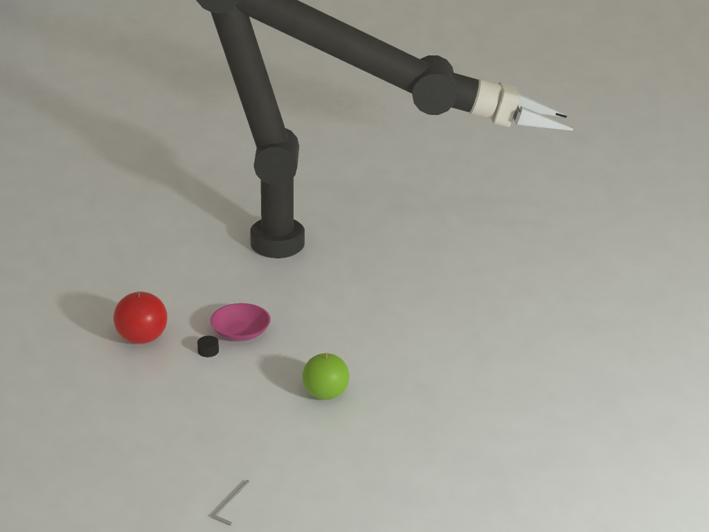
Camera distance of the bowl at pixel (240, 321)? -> about 2.06 m
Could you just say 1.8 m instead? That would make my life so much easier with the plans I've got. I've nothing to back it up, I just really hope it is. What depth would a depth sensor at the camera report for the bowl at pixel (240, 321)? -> about 2.06 m
